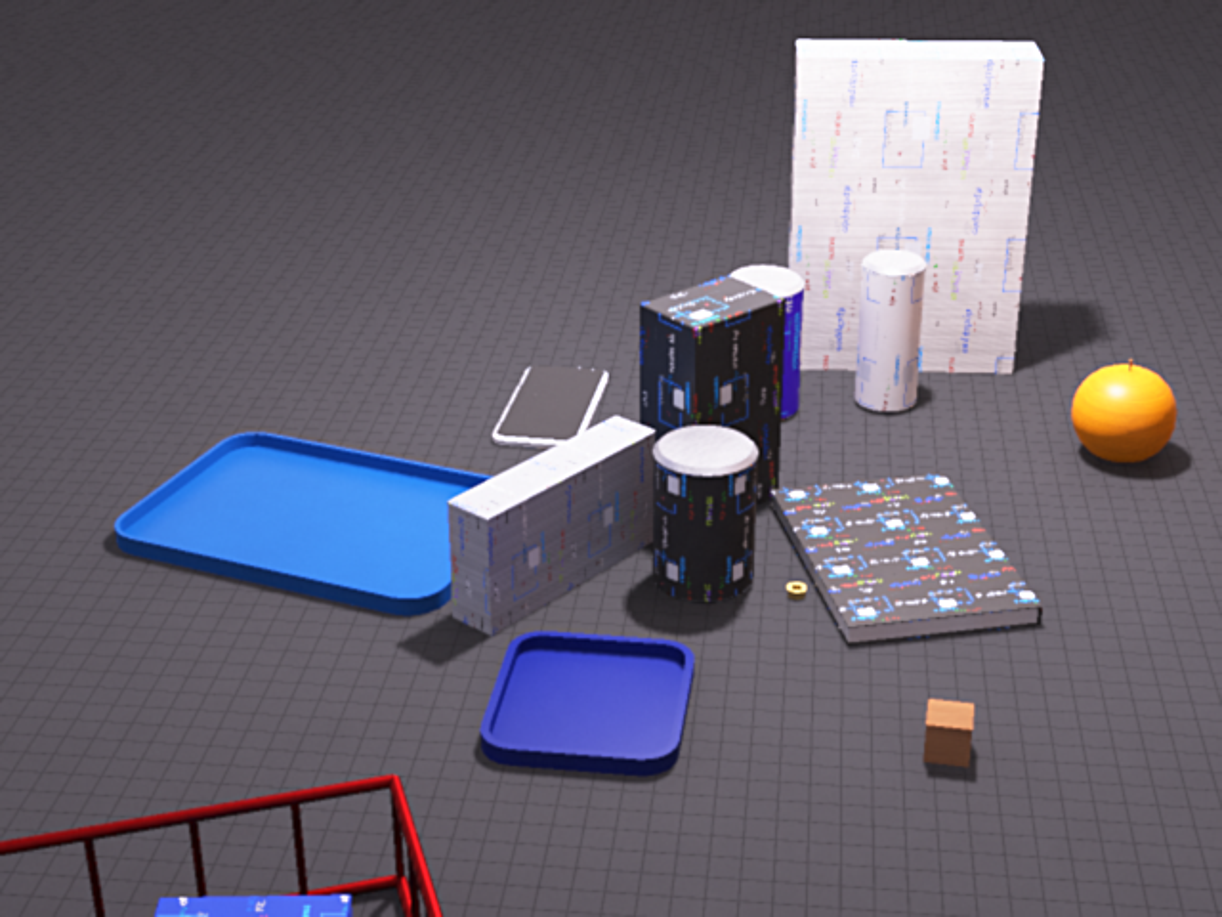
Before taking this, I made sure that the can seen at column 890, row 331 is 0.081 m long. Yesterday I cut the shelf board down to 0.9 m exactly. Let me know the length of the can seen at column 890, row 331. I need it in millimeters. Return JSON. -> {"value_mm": 81}
